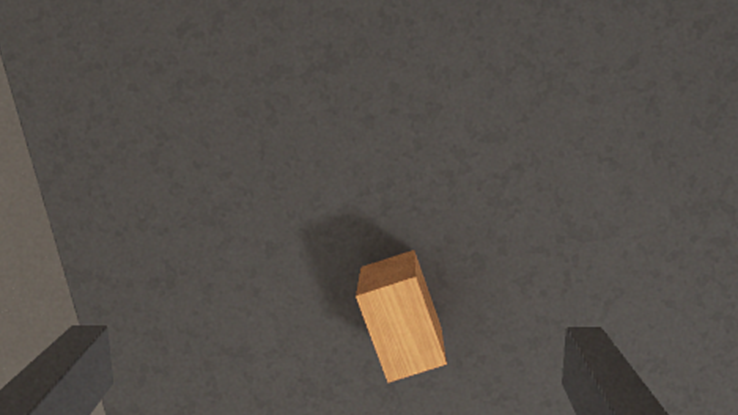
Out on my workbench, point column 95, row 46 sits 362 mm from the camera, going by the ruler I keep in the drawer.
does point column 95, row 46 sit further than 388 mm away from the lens Nope
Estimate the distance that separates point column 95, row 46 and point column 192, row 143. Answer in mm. About 70 mm
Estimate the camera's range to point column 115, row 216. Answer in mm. About 383 mm
